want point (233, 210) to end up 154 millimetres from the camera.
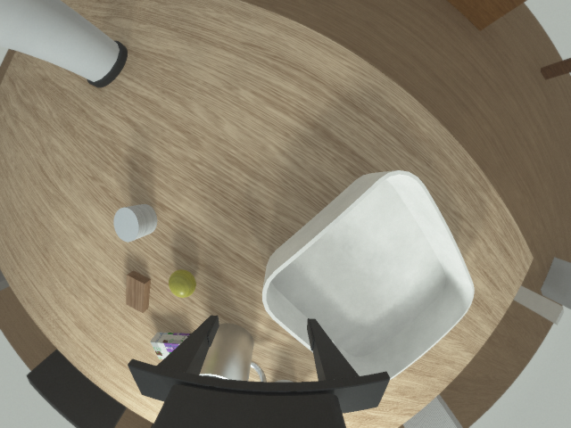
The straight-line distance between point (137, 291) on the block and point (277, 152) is 294 millimetres.
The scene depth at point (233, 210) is 287 millimetres.
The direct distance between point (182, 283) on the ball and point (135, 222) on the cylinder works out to 100 millimetres.
